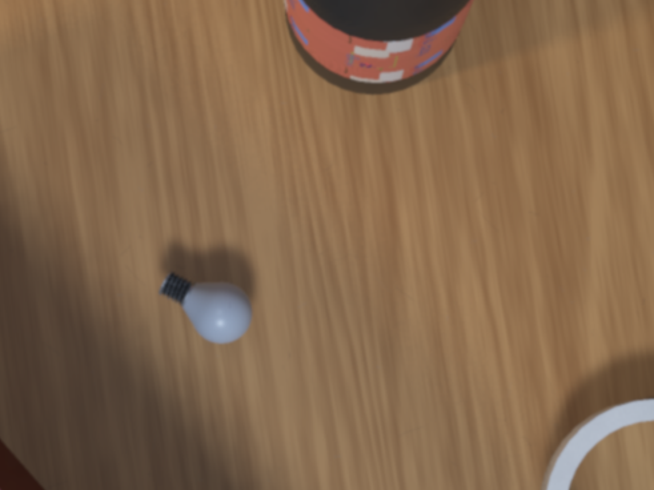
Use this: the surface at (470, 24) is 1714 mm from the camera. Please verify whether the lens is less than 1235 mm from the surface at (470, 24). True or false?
false
